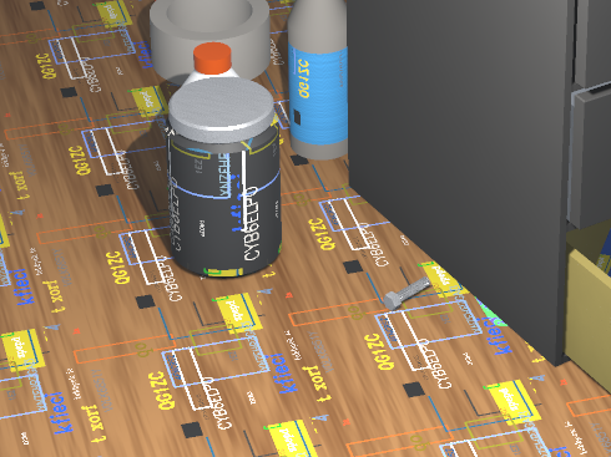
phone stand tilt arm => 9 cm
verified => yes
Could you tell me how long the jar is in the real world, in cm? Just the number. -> 16
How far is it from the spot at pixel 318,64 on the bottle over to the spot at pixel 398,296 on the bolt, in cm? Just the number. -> 24
